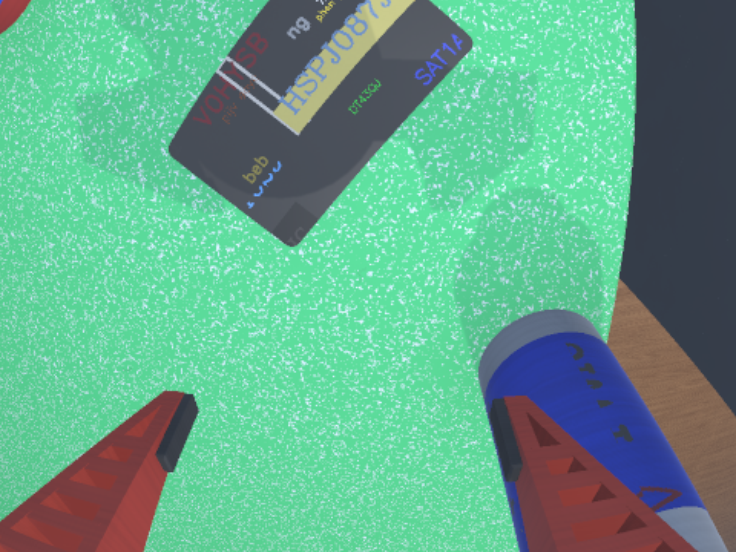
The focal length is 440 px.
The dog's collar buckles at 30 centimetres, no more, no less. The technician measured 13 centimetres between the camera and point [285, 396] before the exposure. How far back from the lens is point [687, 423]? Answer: about 89.1 centimetres
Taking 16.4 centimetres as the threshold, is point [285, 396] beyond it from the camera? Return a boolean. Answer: false
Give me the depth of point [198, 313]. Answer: about 11.8 centimetres
